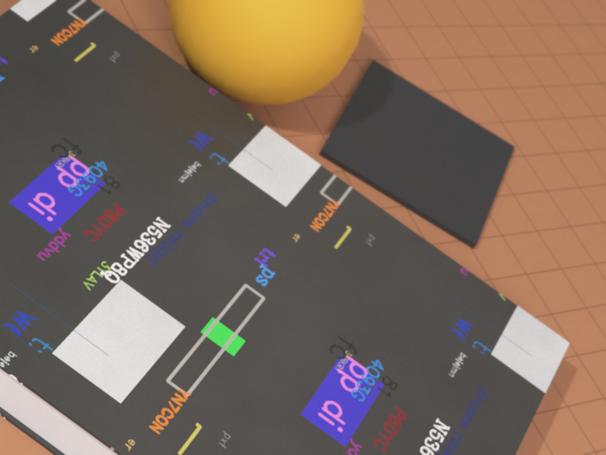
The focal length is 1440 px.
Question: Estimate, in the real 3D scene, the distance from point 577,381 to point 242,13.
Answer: It's about 16.2 centimeters.

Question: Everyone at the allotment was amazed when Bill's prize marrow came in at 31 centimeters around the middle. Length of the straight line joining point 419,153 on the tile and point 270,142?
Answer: approx 7.5 centimeters

